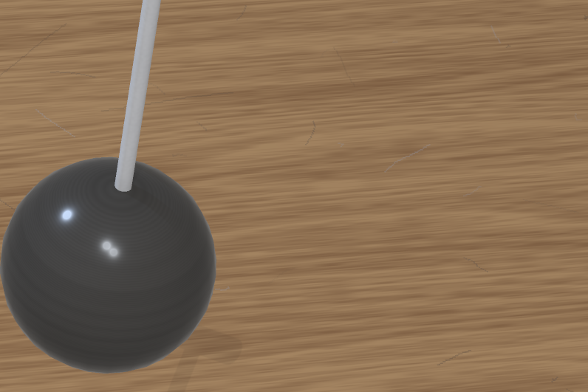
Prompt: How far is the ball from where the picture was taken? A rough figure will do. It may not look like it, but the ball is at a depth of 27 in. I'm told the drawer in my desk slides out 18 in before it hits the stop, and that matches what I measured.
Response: I'll go with the given 27 in.

